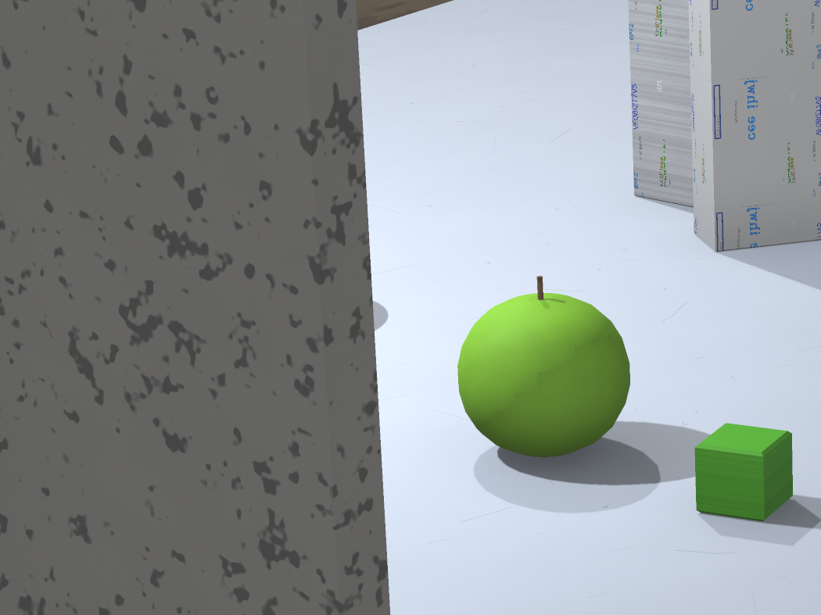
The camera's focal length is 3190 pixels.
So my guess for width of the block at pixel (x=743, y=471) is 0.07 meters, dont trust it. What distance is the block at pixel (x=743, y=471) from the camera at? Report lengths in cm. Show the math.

Physical size ≈ 4.2 cm
Edge pixels: (695, 465), (792, 478)
Size in pixels = √((792 − 695)² + (478 − 465)²) = 98 px
Distance from the camera = focal length × physical size / size in pixels = 3190 × 4.2 / 98 = 136.7 cm
